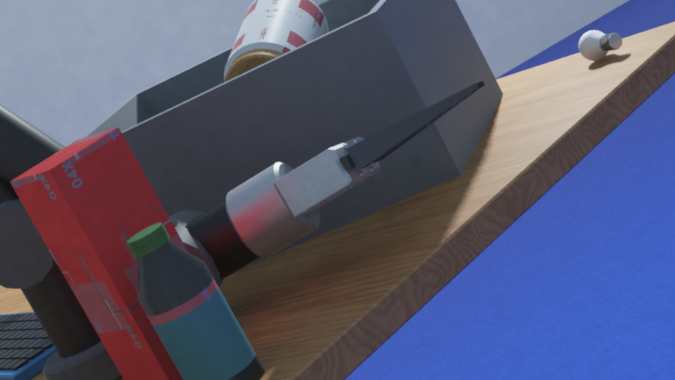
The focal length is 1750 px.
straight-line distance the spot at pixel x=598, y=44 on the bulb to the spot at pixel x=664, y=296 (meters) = 1.35
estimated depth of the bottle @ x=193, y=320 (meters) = 1.3
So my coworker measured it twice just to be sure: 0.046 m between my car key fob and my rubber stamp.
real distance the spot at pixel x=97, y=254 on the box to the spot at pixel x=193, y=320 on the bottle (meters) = 0.1
